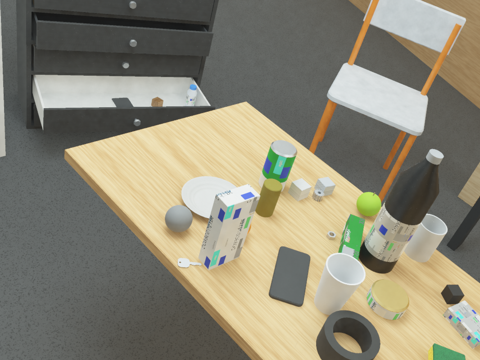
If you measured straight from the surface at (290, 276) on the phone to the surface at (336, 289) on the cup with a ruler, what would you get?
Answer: 128 millimetres.
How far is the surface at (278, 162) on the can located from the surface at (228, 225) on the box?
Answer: 291 millimetres.
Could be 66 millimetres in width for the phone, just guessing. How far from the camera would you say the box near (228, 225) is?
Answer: 982 millimetres.
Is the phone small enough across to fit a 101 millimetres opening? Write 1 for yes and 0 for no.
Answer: 1
